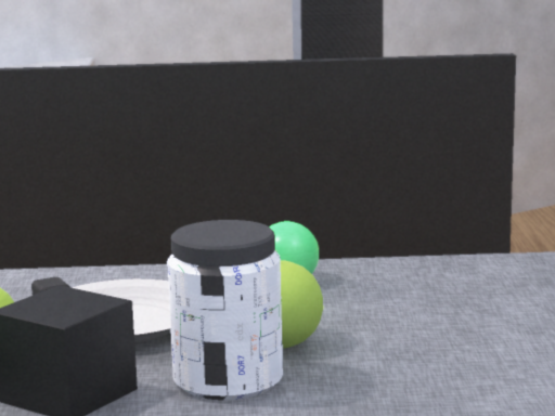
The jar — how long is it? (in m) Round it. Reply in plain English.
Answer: 0.13 meters or so.
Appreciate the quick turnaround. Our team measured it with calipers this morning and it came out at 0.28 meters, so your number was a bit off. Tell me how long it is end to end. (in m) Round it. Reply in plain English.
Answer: 0.28 meters end to end.
